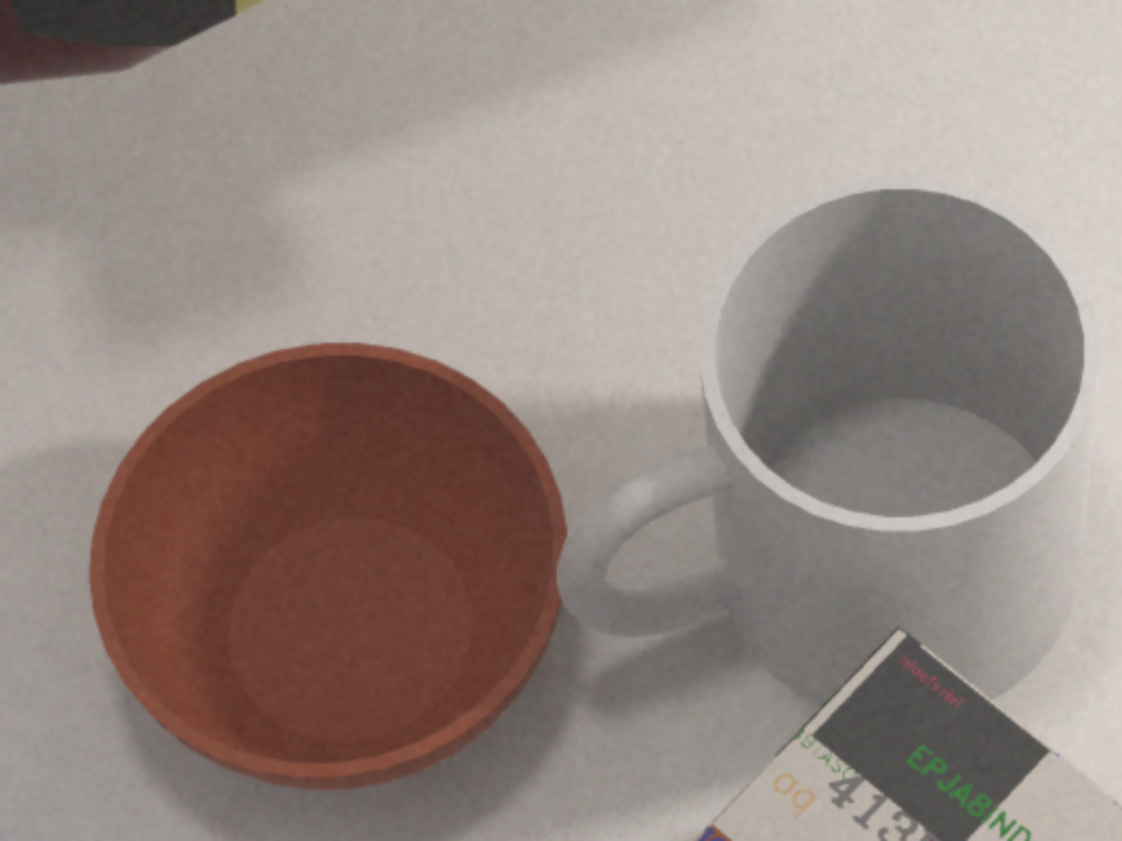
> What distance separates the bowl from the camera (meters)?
I'd say 0.907 m.
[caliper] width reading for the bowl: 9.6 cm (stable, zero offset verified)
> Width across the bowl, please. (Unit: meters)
It's 0.096 m.
